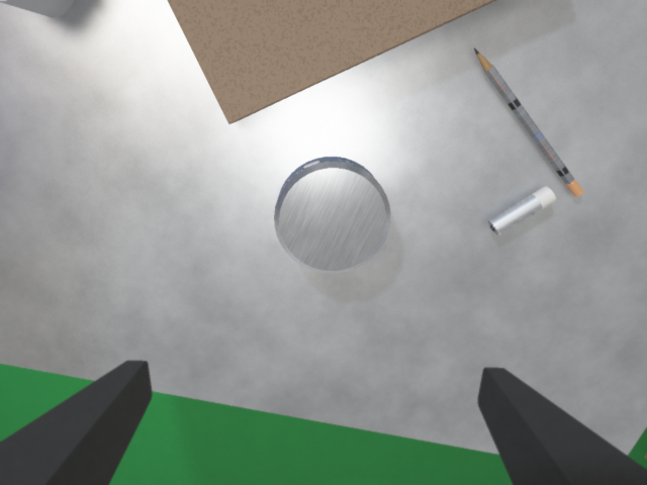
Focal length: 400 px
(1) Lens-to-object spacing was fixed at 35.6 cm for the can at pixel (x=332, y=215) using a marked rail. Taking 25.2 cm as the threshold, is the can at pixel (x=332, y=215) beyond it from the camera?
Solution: Yes
